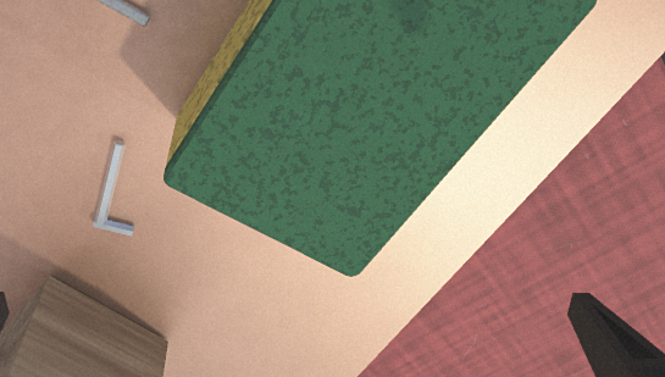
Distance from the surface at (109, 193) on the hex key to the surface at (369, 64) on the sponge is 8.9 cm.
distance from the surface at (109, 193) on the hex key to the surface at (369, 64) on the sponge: 8.9 cm
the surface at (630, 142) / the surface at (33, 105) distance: 16.9 cm
